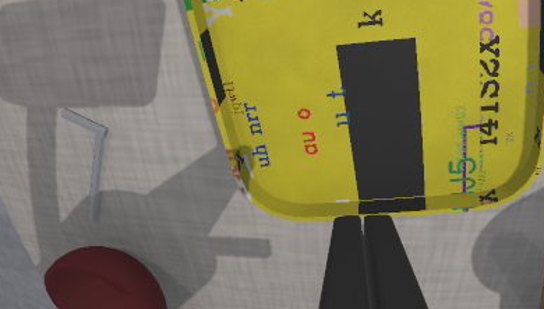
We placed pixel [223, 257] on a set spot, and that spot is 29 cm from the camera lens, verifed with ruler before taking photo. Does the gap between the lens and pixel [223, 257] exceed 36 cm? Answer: No
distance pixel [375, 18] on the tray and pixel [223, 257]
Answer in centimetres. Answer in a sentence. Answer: The segment joining pixel [375, 18] on the tray and pixel [223, 257] has a length of 18 cm.
